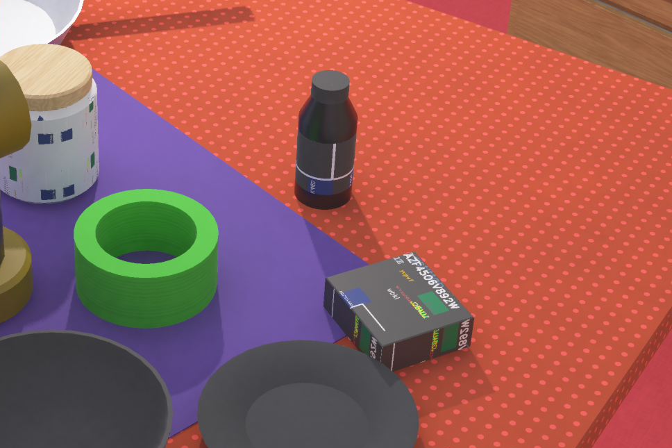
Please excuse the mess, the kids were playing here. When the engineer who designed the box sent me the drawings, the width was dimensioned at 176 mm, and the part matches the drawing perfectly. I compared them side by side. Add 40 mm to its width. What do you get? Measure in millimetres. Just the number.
216
